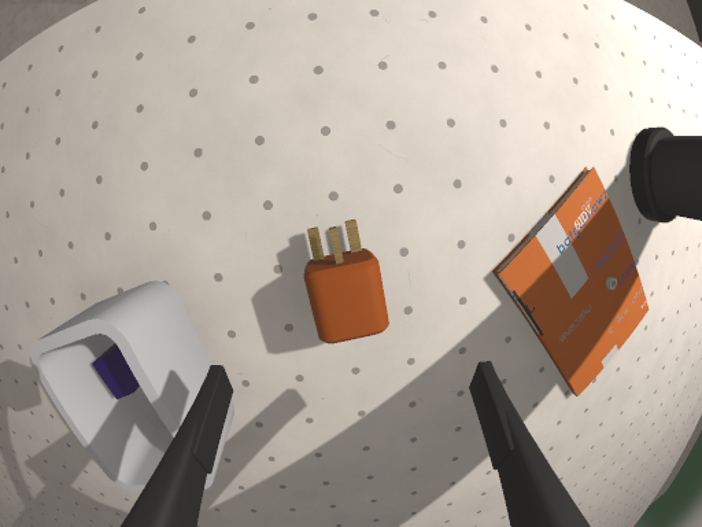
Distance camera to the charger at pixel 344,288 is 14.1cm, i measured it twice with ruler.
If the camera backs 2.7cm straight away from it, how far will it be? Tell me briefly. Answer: That comes to 16.8cm.
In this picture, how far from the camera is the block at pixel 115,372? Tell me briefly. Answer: It's 14.4cm away.
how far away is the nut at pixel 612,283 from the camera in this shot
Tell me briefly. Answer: The depth is 18.6cm.
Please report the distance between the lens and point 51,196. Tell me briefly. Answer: That's 14.5cm.
